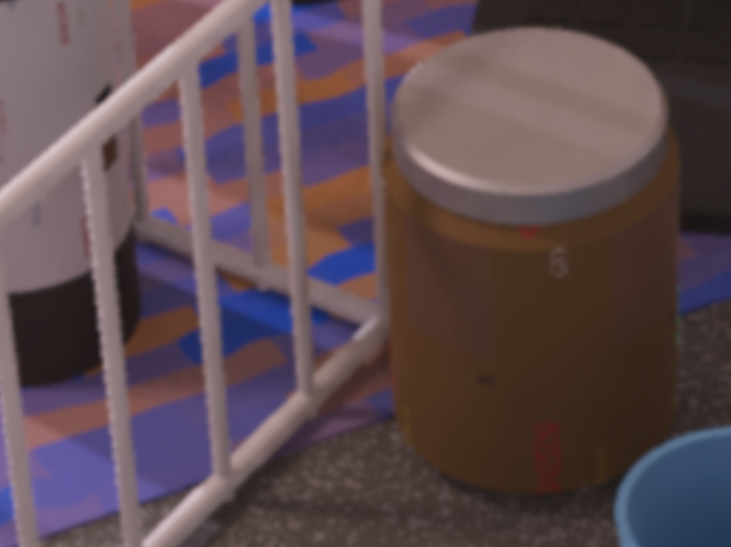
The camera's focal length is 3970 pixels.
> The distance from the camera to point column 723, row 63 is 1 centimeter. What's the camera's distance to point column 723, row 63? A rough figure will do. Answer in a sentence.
Roughly 138 centimeters. The 1 centimeter figure must have the wrong number or unit.
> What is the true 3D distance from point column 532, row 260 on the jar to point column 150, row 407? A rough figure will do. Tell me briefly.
Close to 16 centimeters.
